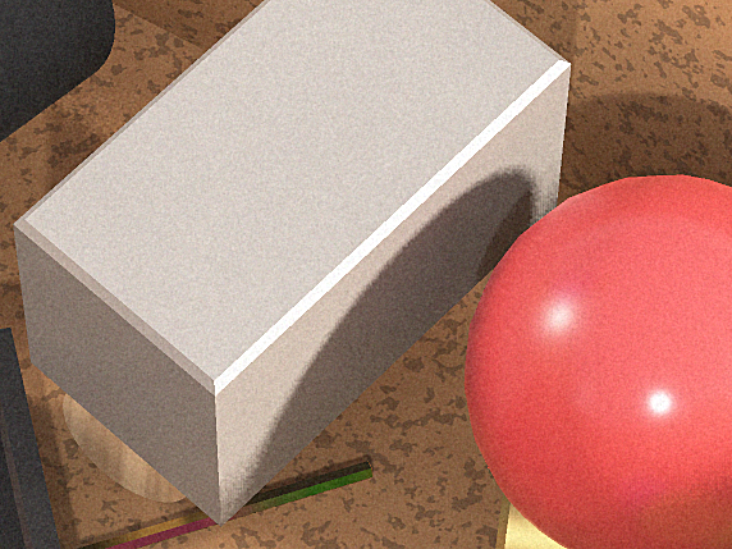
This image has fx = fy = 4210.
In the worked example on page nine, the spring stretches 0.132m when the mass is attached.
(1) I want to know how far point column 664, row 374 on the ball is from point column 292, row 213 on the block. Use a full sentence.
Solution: The vector from point column 664, row 374 on the ball to point column 292, row 213 on the block has a length of 0.068m.
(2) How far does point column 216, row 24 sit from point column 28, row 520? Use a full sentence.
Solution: The vector from point column 28, row 520 to point column 216, row 24 has a length of 0.131m.
